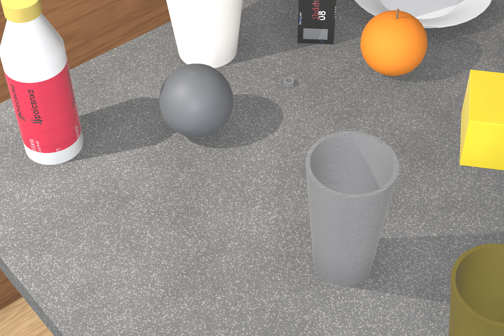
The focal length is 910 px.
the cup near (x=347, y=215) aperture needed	0.058 m.
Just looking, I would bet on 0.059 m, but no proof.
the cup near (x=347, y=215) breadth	0.058 m.
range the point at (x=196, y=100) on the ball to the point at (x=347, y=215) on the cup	0.206 m.
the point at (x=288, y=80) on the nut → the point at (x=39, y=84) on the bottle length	0.253 m.
